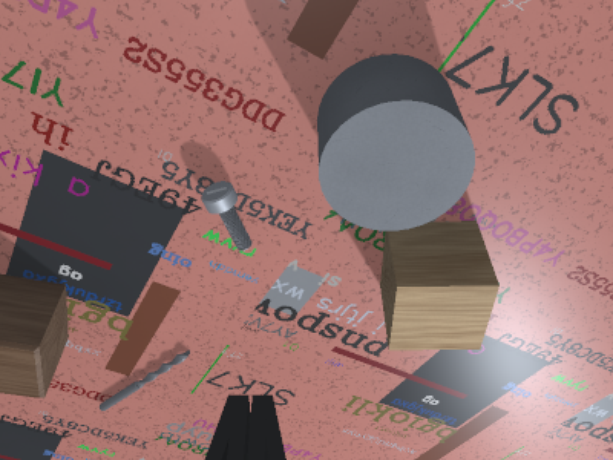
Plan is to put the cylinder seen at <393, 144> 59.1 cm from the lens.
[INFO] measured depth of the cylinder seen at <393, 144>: 15.2 cm.
